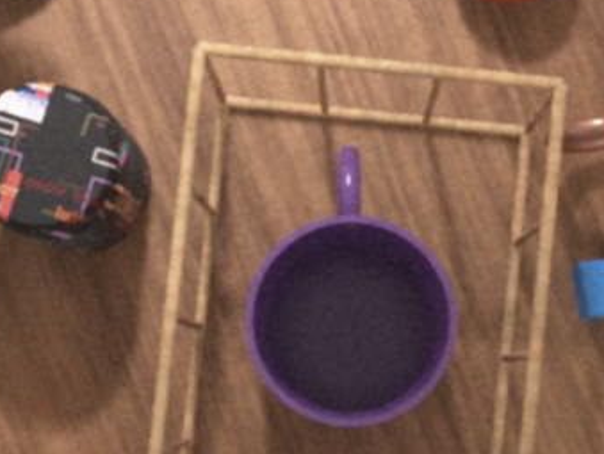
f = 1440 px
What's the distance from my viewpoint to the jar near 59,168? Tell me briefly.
Relative to the camera, the jar near 59,168 sits at a depth of 61 centimetres.
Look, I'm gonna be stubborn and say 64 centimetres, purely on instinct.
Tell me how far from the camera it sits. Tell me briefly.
In camera coordinates, the jar near 59,168 has a depth of 61 centimetres.
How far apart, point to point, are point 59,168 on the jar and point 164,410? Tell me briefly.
Straight-line distance, point 59,168 on the jar to point 164,410: 11 centimetres.
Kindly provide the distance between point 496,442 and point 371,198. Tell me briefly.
Straight-line distance, point 496,442 to point 371,198: 13 centimetres.
